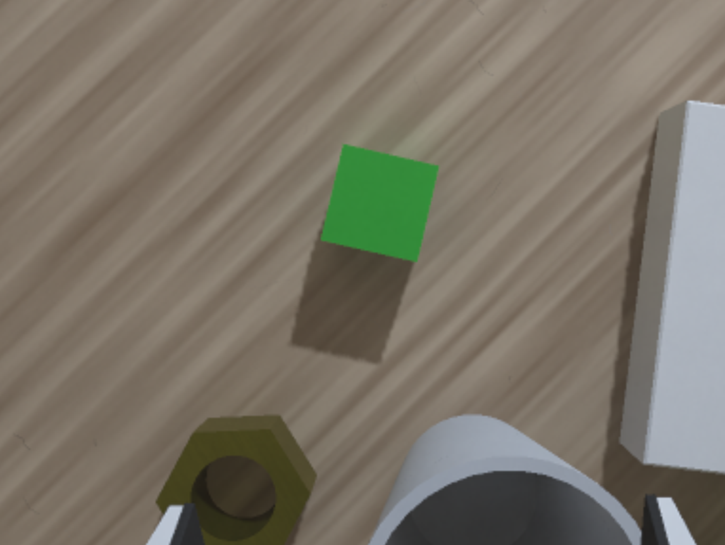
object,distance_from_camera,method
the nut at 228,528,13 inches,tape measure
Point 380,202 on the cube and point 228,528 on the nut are 5.3 inches apart.
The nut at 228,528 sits 13 inches from the camera.
